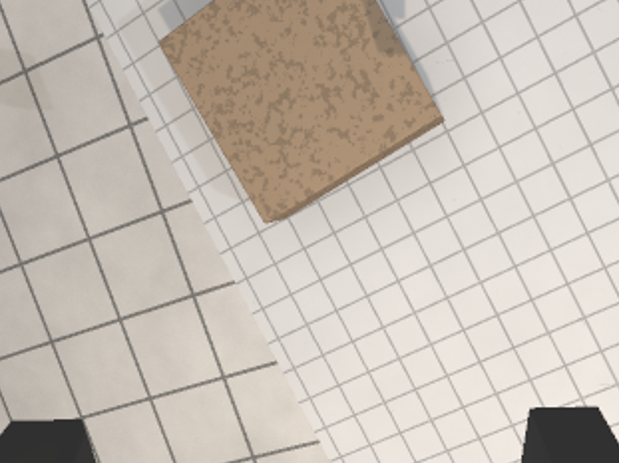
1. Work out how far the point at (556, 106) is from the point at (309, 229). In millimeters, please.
roughly 136mm
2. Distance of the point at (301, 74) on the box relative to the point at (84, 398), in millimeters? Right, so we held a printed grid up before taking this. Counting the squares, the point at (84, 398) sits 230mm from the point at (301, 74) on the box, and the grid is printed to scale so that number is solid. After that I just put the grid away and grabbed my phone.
Straight line: 230mm.
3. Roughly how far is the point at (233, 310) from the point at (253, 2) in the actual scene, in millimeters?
It comes to 154mm.
